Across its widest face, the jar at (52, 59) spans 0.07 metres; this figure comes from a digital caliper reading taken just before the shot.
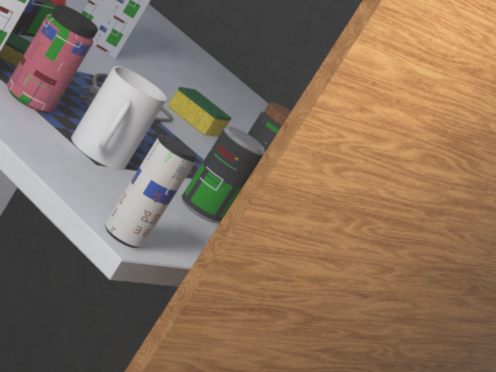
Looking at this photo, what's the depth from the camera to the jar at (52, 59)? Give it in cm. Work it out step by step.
Real size = 7.0 cm (given)
Opposite edges: (29, 45), (75, 72)
Apparent size = √((75 - 29)² + (72 - 45)²) = 53 px
Focal length ≈ 1480 px
Distance = focal length × real size / apparent size = 1480 × 7.0 / 53 = 195.5 cm
